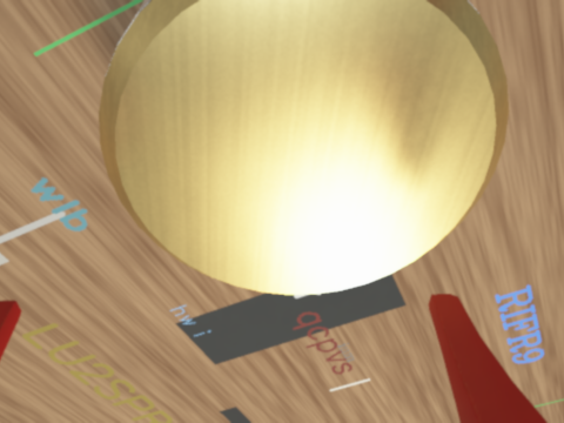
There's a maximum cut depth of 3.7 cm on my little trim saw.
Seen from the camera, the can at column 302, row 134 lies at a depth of 9.7 cm.
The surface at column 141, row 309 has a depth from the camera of 18.1 cm.
